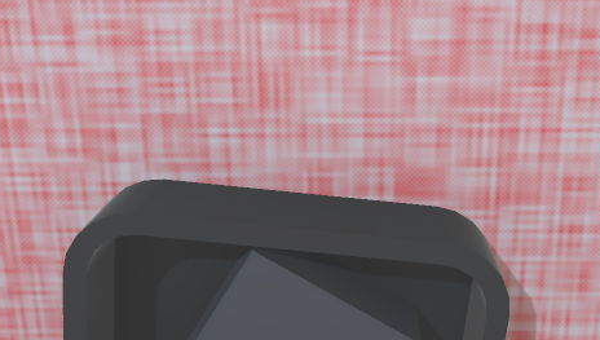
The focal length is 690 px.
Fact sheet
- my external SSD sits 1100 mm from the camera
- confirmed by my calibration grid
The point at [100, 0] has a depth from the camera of 170 mm.
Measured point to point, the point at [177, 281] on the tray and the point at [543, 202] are 100 mm apart.
